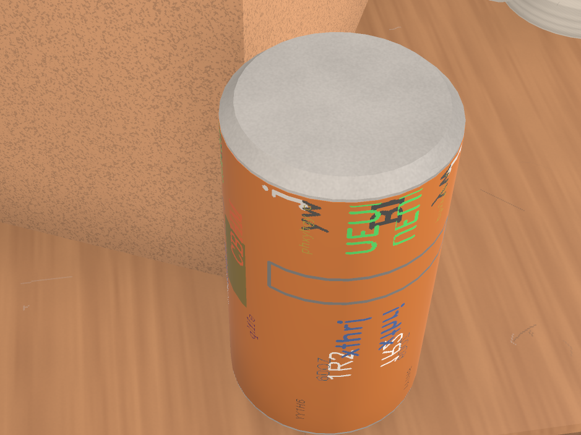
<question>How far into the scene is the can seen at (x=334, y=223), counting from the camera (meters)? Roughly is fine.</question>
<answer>The distance from the camera to the can seen at (x=334, y=223) is 0.25m.</answer>
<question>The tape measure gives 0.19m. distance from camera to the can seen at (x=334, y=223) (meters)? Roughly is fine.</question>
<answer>The depth of the can seen at (x=334, y=223) is 0.19m.</answer>
